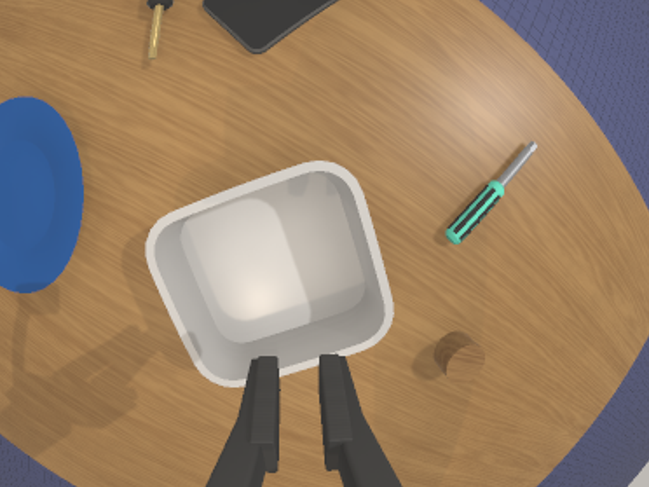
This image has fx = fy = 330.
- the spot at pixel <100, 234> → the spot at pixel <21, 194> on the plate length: 10 centimetres
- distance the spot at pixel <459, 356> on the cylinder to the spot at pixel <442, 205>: 13 centimetres
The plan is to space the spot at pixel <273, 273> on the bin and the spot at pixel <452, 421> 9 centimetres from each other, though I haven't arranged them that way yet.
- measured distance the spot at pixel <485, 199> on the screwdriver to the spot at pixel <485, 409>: 24 centimetres
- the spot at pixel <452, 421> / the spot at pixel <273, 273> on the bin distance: 26 centimetres
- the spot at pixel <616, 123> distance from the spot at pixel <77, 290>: 173 centimetres
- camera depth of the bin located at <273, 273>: 26 centimetres
